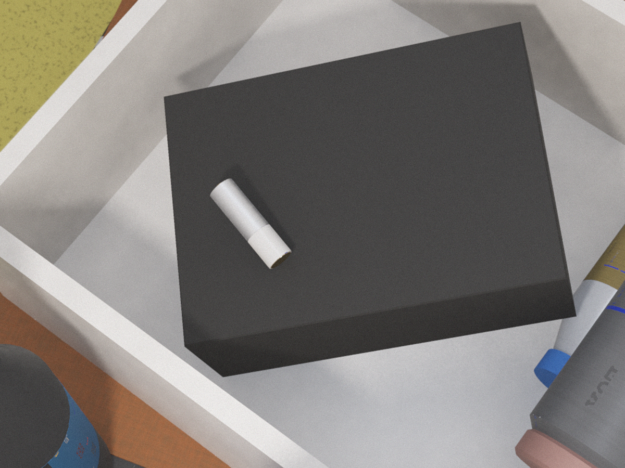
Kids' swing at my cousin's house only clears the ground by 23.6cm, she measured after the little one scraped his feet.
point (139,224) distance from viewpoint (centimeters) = 84.4
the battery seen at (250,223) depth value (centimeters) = 73.5
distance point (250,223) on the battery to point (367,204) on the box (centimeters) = 6.1
